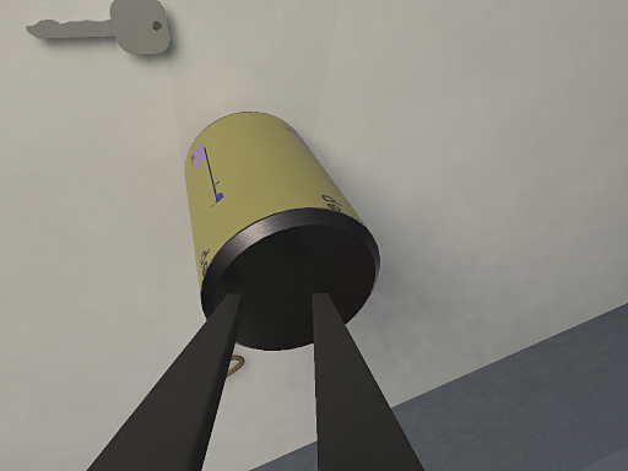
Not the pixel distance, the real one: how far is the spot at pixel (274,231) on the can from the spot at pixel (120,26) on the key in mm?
Close to 124 mm.
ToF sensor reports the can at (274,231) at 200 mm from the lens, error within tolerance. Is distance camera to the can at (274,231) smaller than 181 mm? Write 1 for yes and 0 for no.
0
